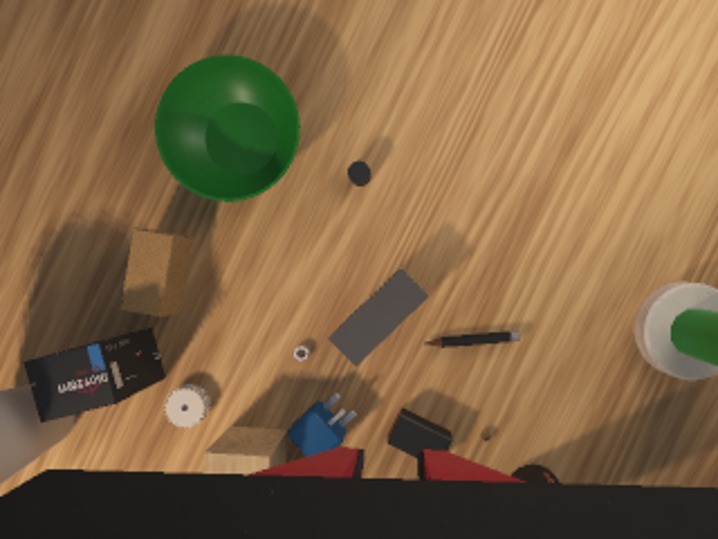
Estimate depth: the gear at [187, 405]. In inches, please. ~16.7 inches
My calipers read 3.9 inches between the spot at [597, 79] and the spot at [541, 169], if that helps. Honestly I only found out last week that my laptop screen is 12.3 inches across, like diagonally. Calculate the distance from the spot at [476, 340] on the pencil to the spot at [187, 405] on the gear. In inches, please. ~11 inches
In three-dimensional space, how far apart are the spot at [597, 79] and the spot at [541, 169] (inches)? 3.9 inches
